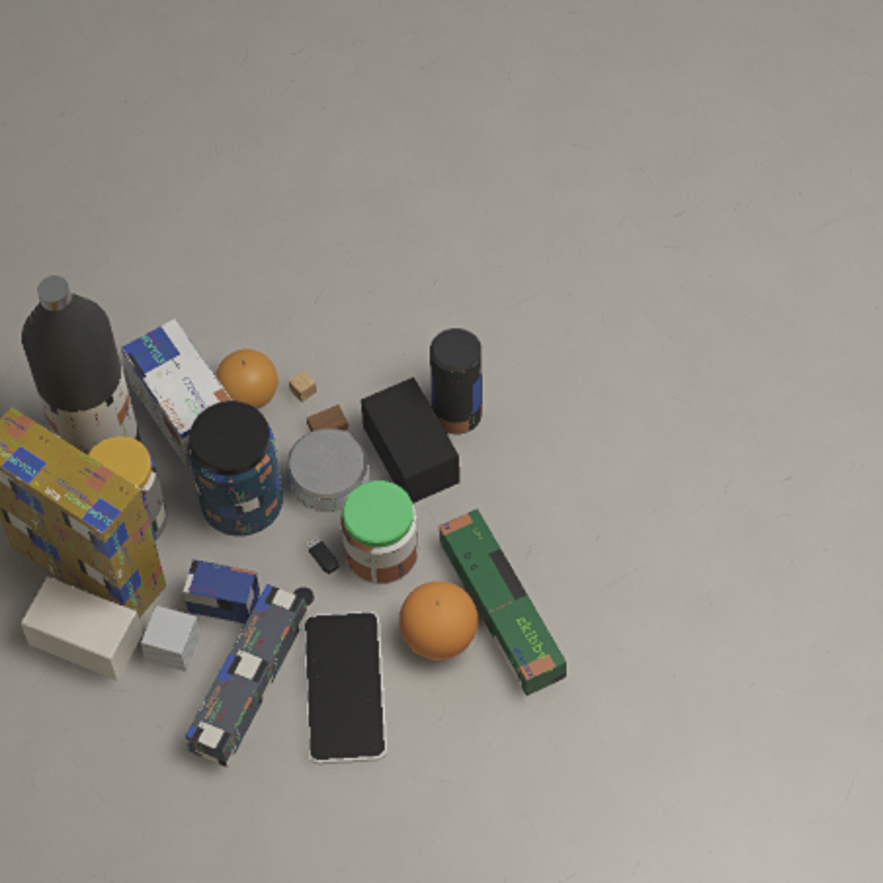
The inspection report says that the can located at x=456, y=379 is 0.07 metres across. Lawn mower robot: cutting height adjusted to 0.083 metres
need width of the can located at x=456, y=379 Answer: 0.07 metres
